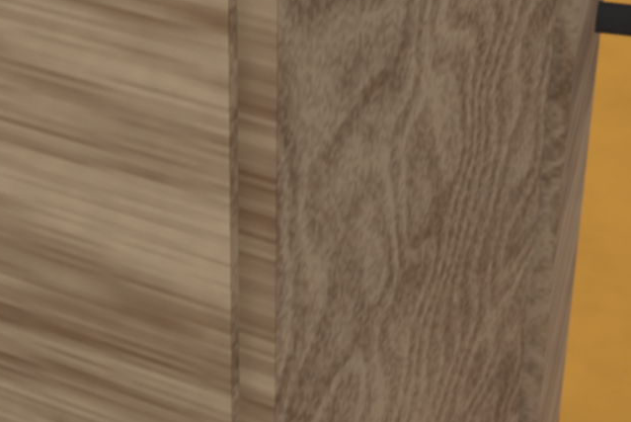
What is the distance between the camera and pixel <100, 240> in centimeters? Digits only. 41
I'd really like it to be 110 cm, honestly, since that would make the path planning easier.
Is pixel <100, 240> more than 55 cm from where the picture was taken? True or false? False.
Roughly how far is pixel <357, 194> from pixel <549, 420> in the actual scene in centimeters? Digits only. 25
